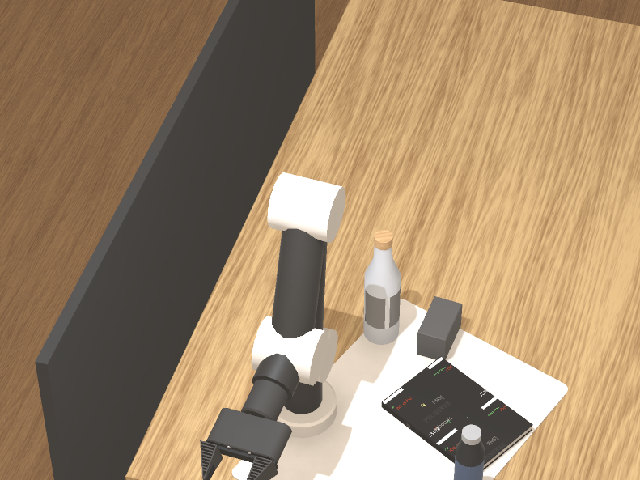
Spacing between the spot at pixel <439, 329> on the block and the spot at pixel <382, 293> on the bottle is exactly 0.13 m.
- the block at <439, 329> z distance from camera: 3.66 m
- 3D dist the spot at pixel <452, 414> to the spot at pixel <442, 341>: 0.14 m
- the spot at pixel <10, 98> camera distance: 5.55 m
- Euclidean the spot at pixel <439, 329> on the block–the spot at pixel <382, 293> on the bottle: 0.13 m
